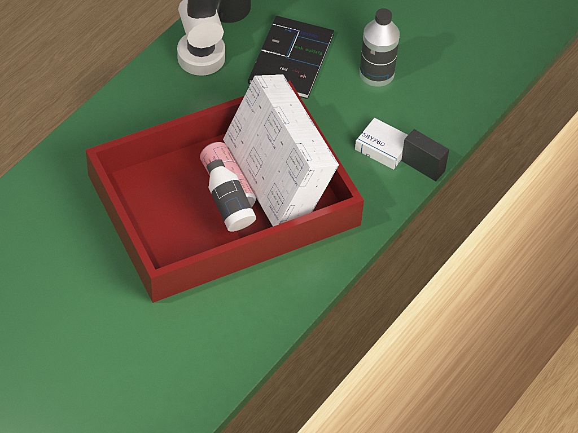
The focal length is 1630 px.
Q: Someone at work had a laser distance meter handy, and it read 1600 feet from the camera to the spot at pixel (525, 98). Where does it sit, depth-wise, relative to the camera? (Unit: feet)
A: About 13.6 feet, going by the photo. Is 1600 feet a typo?
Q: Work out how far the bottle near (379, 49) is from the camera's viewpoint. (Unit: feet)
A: approx. 9.8 feet
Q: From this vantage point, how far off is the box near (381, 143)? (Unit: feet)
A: approx. 9.7 feet
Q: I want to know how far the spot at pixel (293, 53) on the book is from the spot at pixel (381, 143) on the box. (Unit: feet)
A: approx. 0.9 feet
